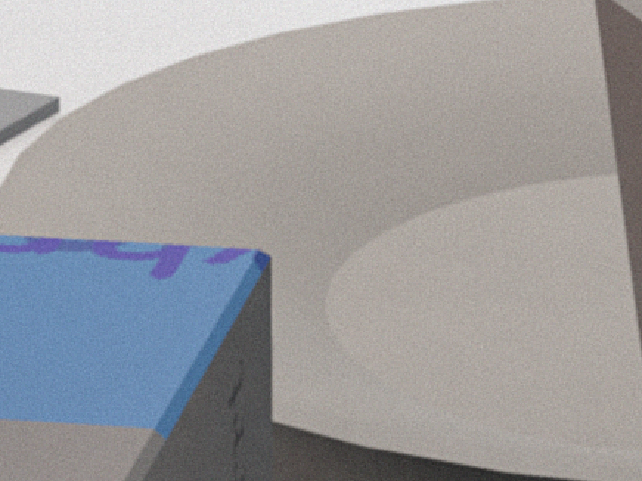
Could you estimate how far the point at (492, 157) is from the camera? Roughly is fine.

0.53 m

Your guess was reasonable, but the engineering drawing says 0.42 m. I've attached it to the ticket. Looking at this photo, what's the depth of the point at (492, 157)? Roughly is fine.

0.42 m

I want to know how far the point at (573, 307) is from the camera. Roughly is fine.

0.38 m

